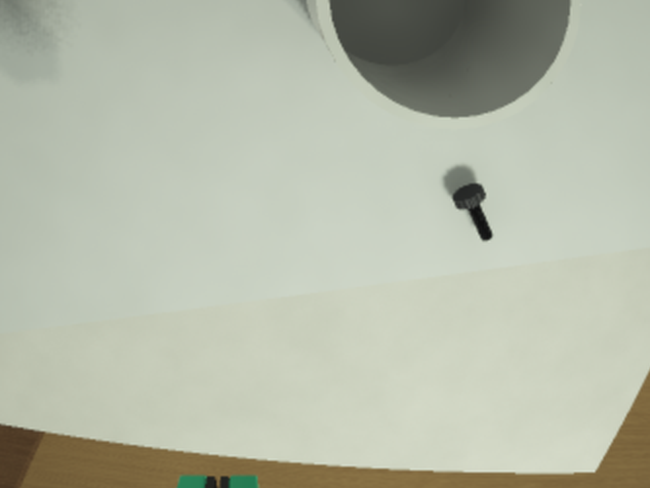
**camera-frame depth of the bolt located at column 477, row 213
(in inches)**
9.9 inches

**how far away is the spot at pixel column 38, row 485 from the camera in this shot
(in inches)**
63.1 inches

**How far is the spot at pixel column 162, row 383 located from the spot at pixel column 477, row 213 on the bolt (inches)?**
7 inches

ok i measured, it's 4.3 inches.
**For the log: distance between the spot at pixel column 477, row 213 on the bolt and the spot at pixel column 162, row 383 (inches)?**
4.3 inches

